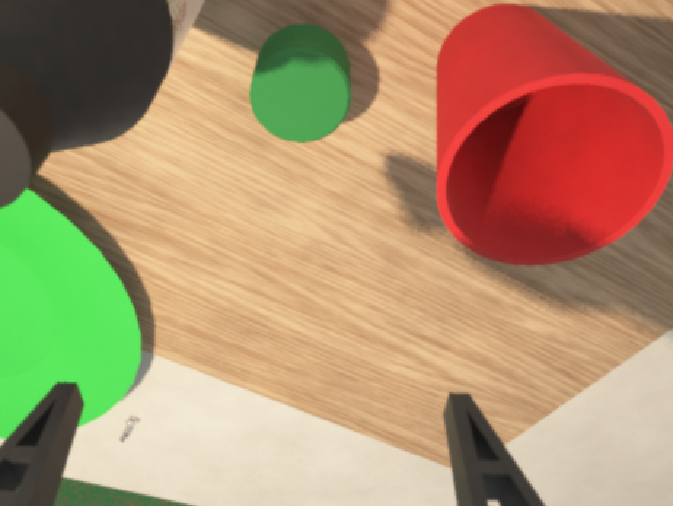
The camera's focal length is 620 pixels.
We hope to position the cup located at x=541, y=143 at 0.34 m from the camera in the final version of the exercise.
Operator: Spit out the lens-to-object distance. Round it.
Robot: 0.27 m.
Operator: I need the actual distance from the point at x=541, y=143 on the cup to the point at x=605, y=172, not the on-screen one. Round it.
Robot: 0.04 m.
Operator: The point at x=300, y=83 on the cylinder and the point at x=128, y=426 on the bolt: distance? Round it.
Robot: 0.31 m.
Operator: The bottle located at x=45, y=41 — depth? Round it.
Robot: 0.13 m.
